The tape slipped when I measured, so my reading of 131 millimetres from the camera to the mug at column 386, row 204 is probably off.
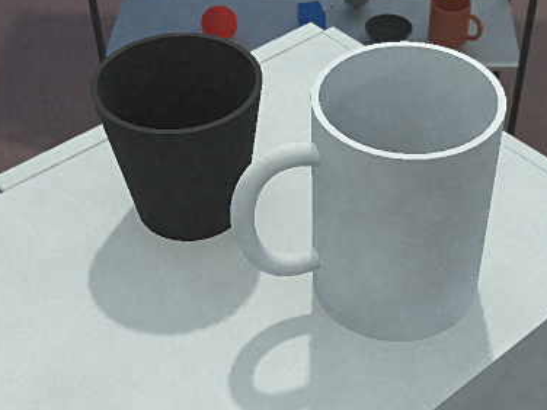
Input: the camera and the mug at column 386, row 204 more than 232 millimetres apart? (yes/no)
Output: Yes
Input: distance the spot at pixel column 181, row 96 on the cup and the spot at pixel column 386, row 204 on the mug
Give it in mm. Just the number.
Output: 157
